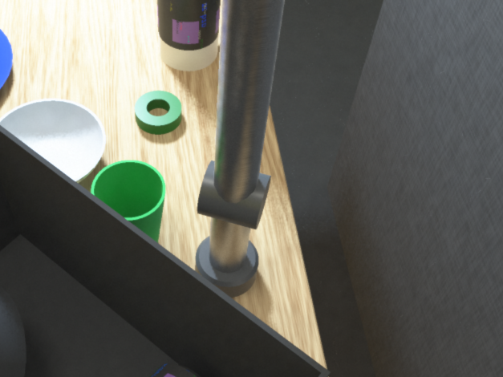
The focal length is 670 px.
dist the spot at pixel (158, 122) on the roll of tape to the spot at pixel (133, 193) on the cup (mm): 155
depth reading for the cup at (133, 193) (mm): 774
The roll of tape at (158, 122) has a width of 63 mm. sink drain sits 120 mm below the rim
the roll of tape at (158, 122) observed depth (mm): 901
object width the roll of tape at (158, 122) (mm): 63
